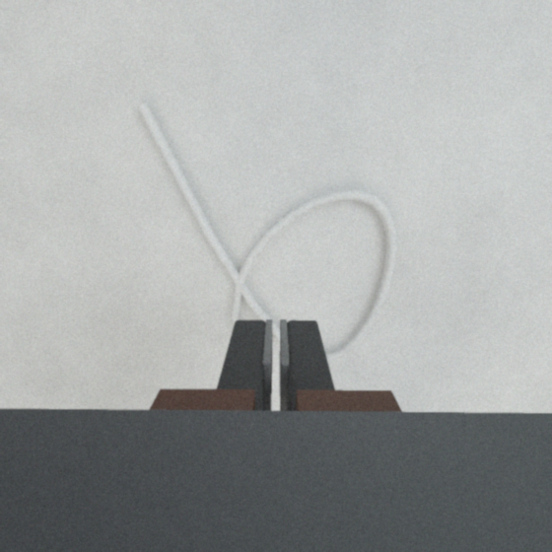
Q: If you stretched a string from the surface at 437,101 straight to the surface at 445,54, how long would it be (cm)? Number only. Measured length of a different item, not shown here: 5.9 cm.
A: 2.3
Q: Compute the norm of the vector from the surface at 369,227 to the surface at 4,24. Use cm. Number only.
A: 25.6
